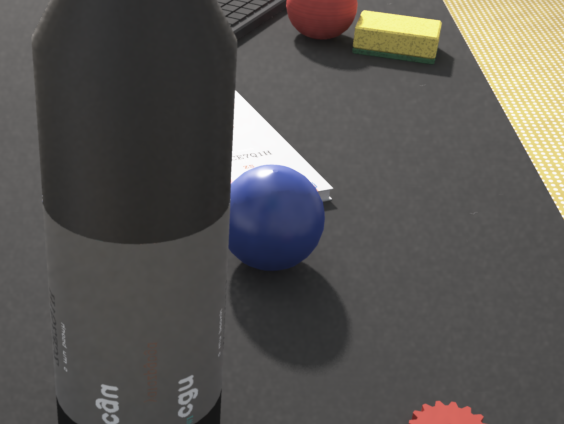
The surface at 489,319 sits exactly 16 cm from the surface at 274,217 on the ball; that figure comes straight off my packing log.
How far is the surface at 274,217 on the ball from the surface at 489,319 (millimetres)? 160 mm
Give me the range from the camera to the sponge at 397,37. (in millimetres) 1030 mm
